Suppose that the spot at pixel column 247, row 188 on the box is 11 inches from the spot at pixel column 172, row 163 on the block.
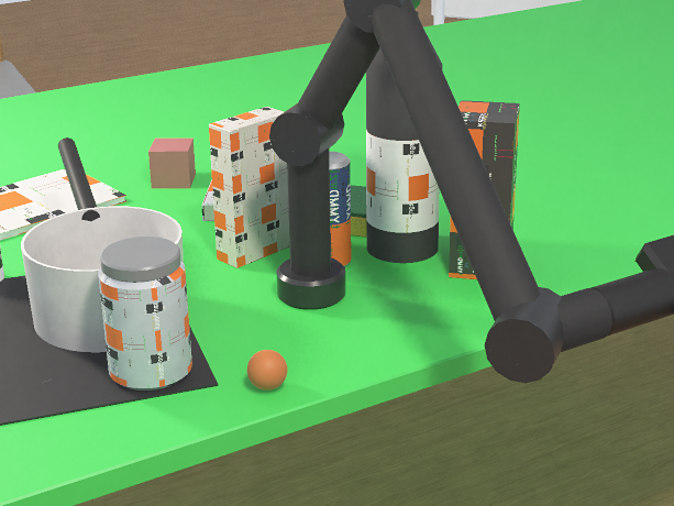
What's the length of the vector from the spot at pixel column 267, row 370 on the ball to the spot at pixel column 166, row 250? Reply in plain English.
I get 5.9 inches.
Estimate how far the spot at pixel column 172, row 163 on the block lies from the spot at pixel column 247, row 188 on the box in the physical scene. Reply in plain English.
No need to estimate: it's 11 inches.
